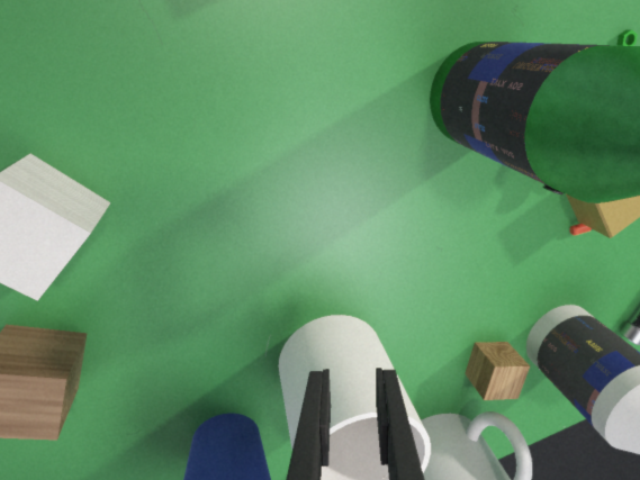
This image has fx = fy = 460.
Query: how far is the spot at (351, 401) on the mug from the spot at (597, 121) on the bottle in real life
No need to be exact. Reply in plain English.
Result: Measured in 3D, the distance from the spot at (597, 121) on the bottle to the spot at (351, 401) on the mug is 17 cm.
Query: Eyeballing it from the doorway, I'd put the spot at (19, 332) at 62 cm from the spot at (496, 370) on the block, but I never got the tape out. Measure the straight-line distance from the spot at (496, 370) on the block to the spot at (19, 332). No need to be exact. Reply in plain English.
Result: Measured in 3D, the distance from the spot at (496, 370) on the block to the spot at (19, 332) is 30 cm.
